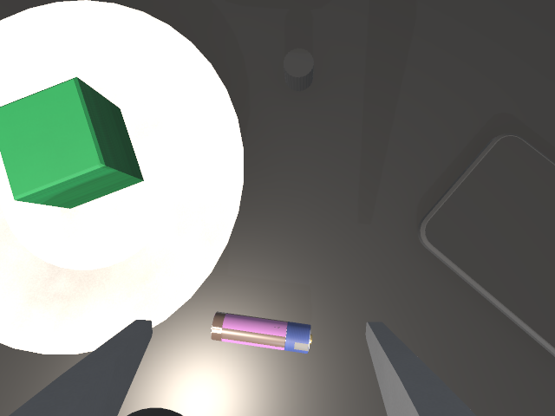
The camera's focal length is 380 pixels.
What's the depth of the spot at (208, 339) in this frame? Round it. 21 centimetres.
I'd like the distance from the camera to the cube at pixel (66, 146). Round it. 17 centimetres.
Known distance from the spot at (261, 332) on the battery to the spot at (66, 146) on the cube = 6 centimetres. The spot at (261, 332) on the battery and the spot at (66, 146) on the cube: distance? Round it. 6 centimetres.
